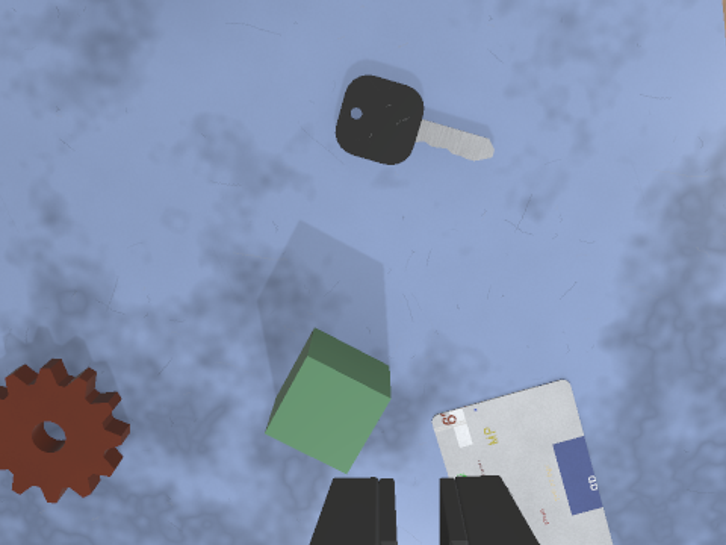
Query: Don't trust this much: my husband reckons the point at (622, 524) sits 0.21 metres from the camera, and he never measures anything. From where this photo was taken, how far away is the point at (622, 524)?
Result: 0.31 metres.
